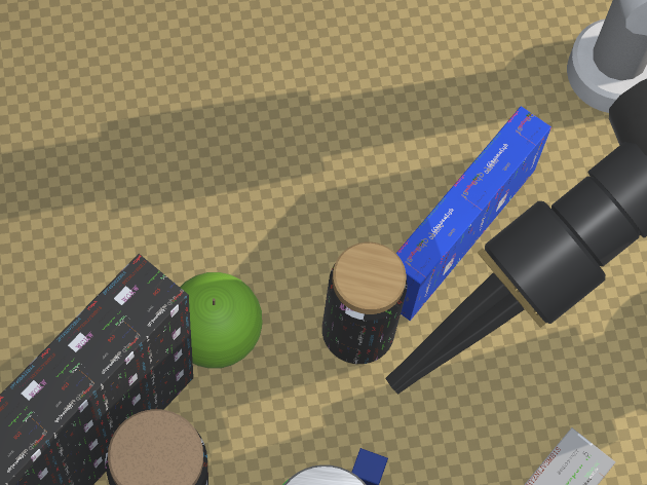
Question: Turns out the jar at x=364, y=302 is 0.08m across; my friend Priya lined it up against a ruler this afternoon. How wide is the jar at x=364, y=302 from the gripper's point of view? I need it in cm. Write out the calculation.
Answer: Physical size ≈ 8.0 cm (from the question)
There's nothing to calculate: the width is 8.0 cm.
